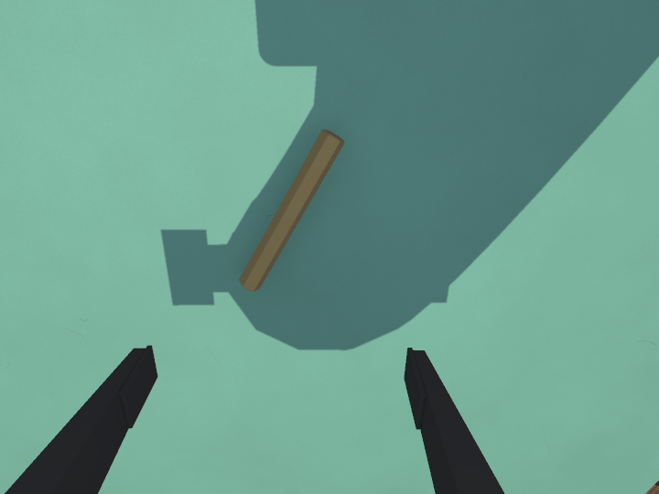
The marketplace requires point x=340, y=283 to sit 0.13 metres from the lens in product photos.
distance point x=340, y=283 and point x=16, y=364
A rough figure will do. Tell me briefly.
Just about 0.14 metres.

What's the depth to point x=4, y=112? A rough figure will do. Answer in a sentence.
It's 0.14 metres away.

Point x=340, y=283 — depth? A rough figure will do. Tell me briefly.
About 0.17 metres from the camera.

